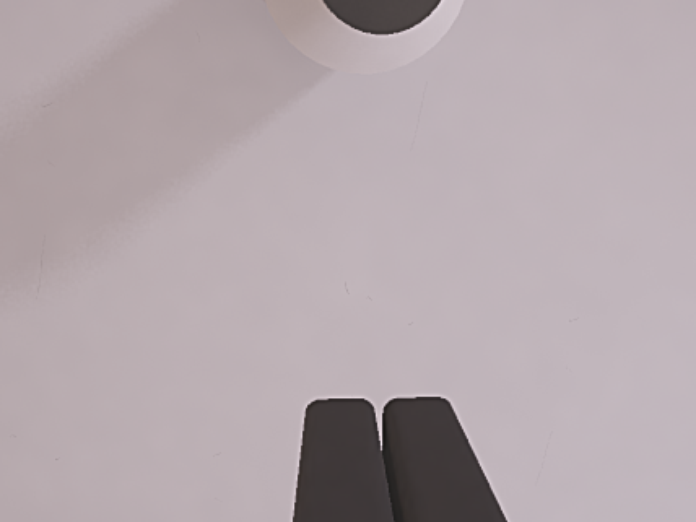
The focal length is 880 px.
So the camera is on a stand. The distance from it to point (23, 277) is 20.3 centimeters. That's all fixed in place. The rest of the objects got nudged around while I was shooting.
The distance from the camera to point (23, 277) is 20.3 centimeters.
